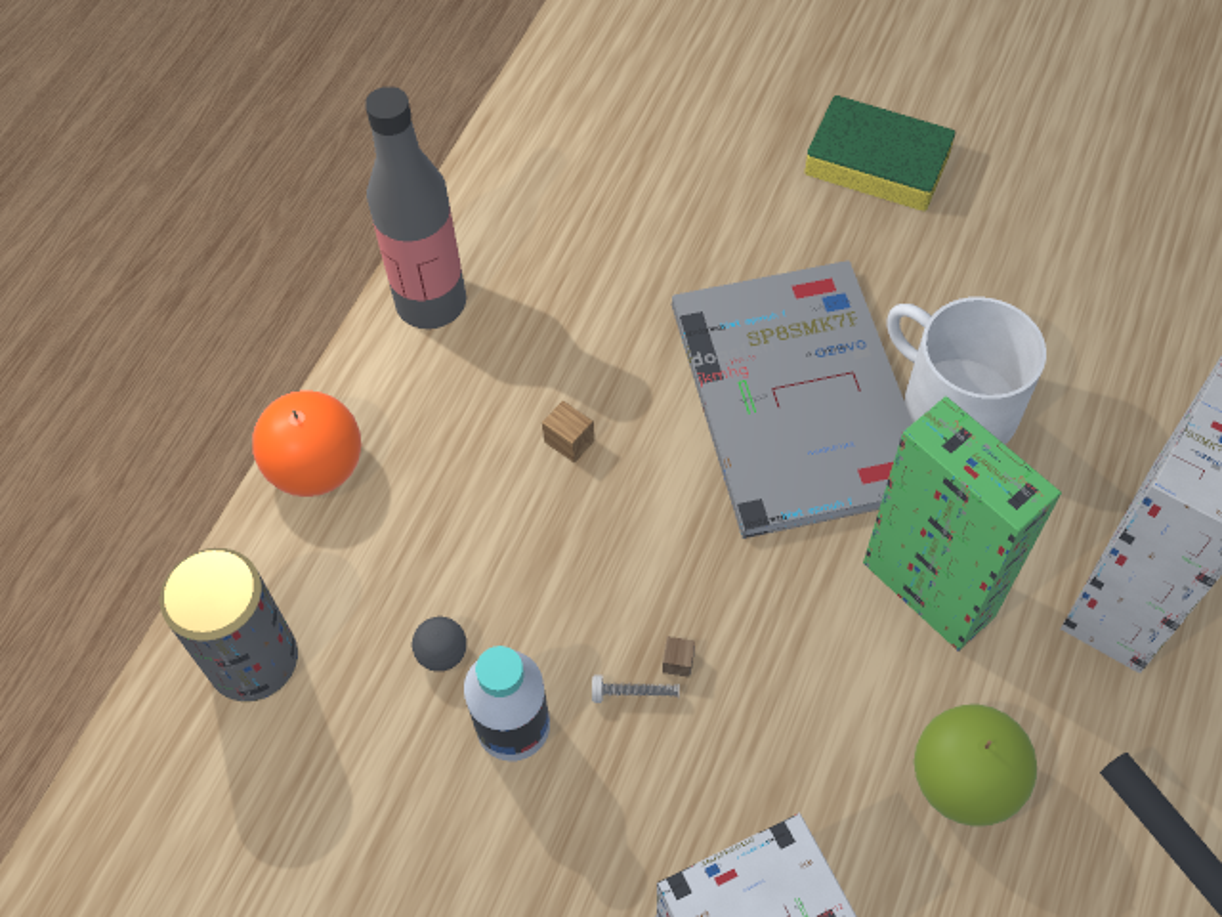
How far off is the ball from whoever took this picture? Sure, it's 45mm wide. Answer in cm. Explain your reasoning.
Actual size ≈ 4.5 cm (given)
Edge pixels: (413, 644), (466, 644)
Size in pixels = 466 - 413 = 53 px
Focal length ≈ 1420 px
Distance = focal length * actual size / size in pixels = 1420 * 4.5 / 53 = 120.6 cm
